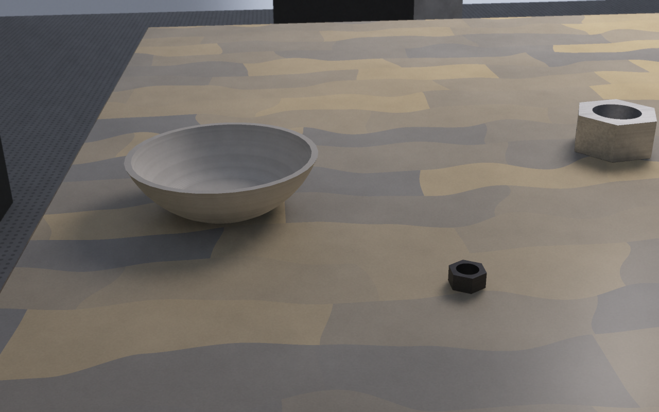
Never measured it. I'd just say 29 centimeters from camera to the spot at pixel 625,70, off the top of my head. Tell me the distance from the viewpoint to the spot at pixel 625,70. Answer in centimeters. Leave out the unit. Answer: 57.8
